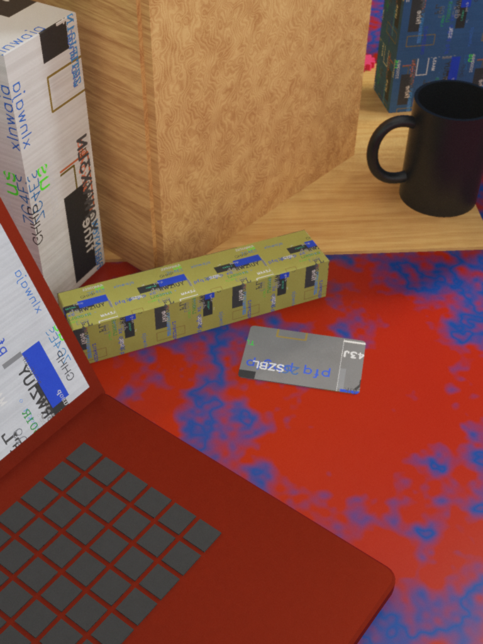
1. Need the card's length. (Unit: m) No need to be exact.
The span of the card along its longest direction is 0.09 m.
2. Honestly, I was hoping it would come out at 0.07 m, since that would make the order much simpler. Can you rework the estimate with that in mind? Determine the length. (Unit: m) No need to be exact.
Along its longest axis, the card measures 0.09 m.
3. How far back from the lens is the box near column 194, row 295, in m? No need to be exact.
The box near column 194, row 295 is at a depth of 0.64 m.
